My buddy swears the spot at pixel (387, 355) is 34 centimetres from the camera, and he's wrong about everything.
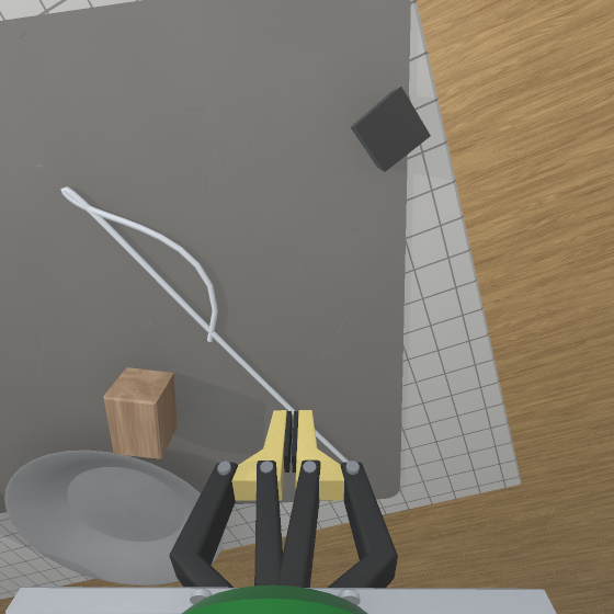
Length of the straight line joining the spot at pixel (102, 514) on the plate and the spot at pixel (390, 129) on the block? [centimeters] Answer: 40.7
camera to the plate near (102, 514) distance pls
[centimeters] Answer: 34.1
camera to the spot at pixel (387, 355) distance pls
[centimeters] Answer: 25.5
